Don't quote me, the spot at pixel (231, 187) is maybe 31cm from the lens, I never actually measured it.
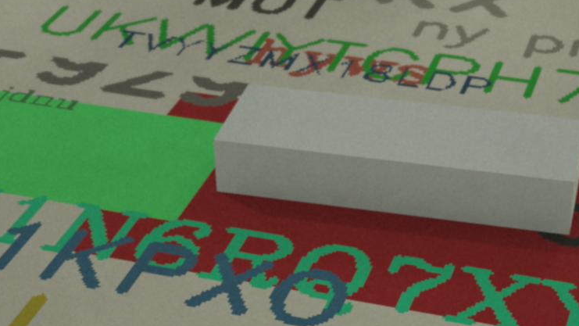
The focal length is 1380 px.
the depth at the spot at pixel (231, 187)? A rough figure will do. About 34cm.
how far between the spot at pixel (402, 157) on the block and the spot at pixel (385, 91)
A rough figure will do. About 6cm.
